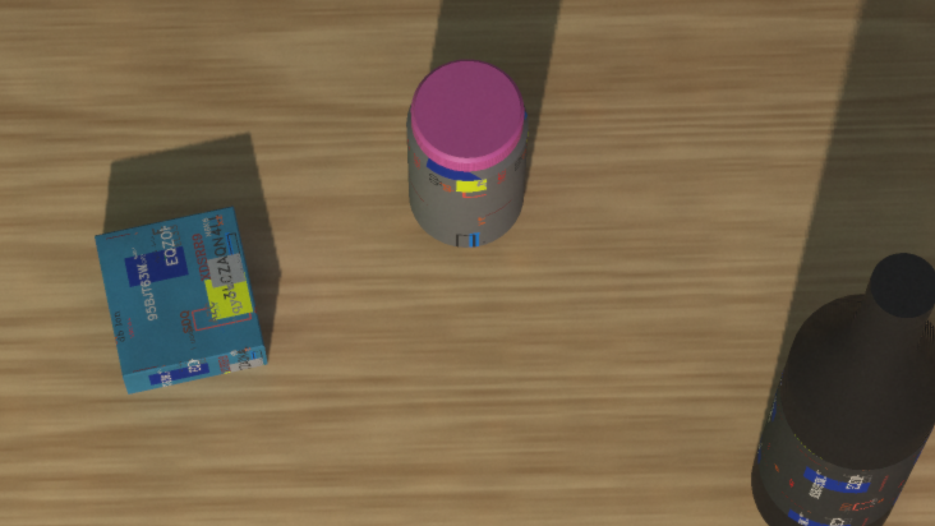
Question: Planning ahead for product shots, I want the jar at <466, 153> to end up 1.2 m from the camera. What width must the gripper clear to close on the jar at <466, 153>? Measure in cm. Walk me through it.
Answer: Distance from the camera ≈ 152.5 cm
Endpoints: (408, 153), (525, 153)
Apparent size = 525 - 408 = 117 px
Focal length ≈ 2990 px
Physical size = distance from the camera * apparent size / focal length = 152.5 * 117 / 2990 = 6.0 cm
